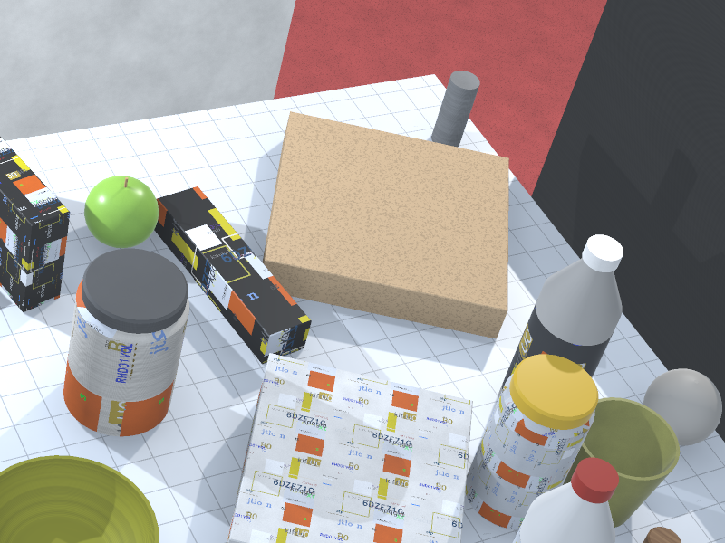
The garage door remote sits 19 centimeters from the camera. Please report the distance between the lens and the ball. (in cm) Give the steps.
Actual span ≈ 6.4 cm
Opposite edges: (661, 374), (712, 431)
Apparent span = √((712 − 661)² + (431 − 374)²) = 76 px
Focal length ≈ 1630 px
Depth = focal length × actual span / apparent span = 1630 × 6.4 / 76 = 137.3 cm
